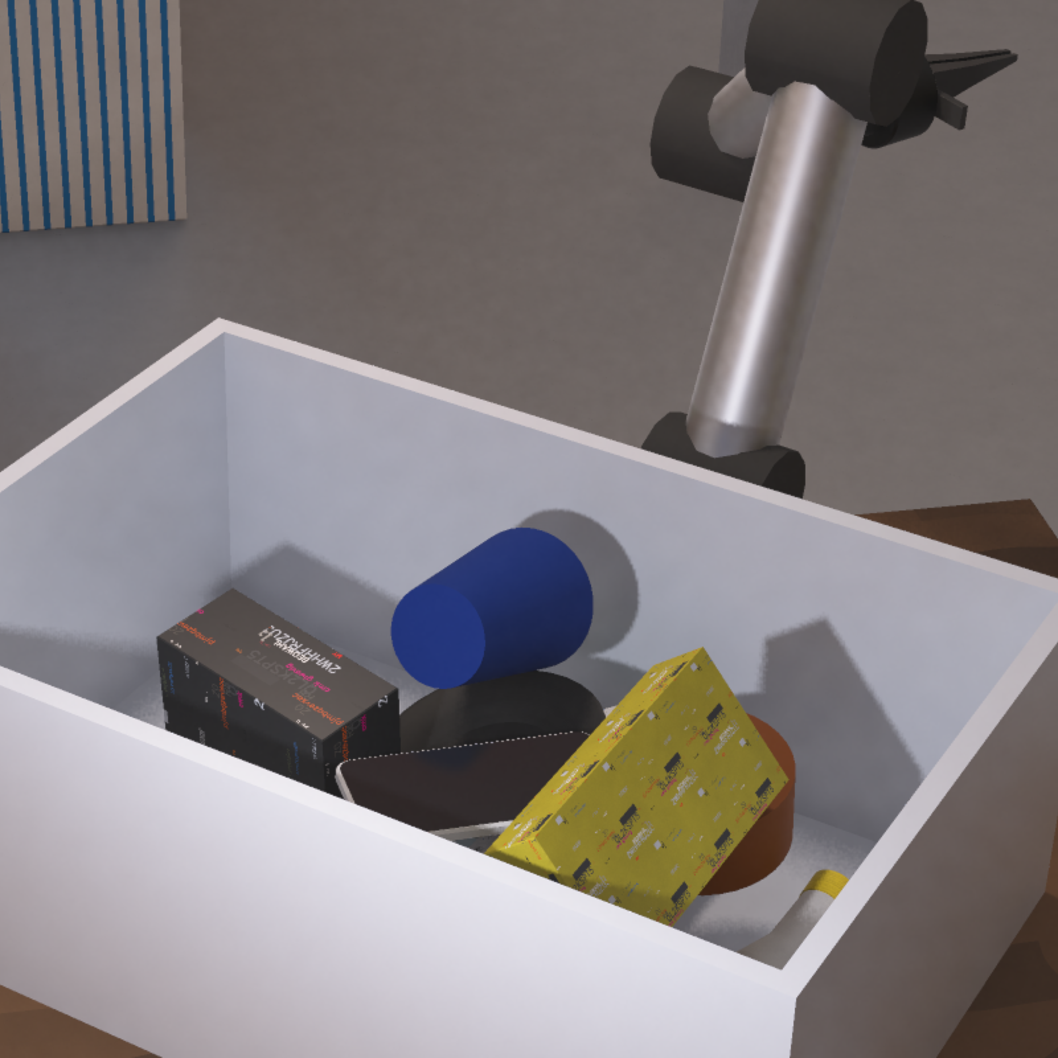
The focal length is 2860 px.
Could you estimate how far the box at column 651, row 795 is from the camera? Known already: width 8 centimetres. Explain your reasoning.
Physical span ≈ 8.0 cm (from the question)
Opposite edges: (584, 742), (719, 864)
Span in pixels = √((719 − 584)² + (864 − 742)²) = 182 px
Distance = focal length × physical span ÷ span in pixels = 2860 × 8.0 ÷ 182 = 125.7 cm
